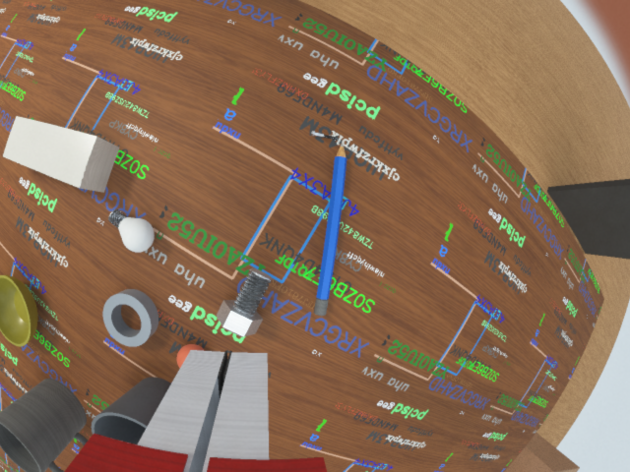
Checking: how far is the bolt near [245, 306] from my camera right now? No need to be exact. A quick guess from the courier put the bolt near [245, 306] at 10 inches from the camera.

About 8 inches.

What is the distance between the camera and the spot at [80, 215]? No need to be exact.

Close to 8 inches.

